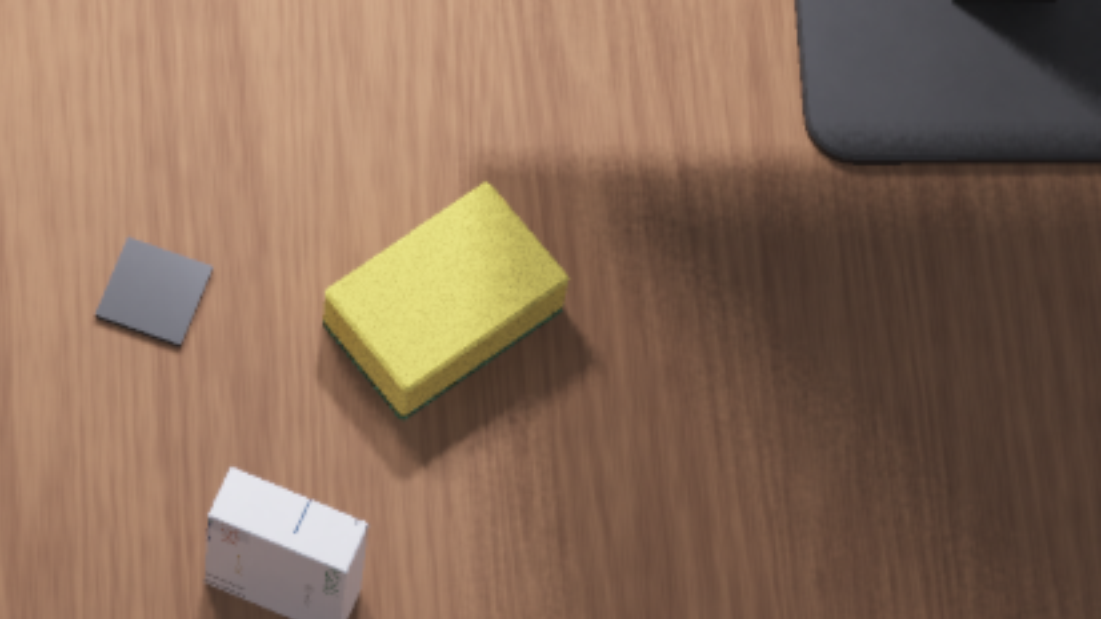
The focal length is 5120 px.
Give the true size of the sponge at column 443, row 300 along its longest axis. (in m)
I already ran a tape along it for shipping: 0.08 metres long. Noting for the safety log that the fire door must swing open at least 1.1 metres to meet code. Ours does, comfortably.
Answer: The answer is 0.08 metres.
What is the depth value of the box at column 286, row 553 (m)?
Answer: The camera is 1.77 metres from the box at column 286, row 553.
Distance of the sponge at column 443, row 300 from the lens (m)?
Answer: 1.85 metres from the camera.
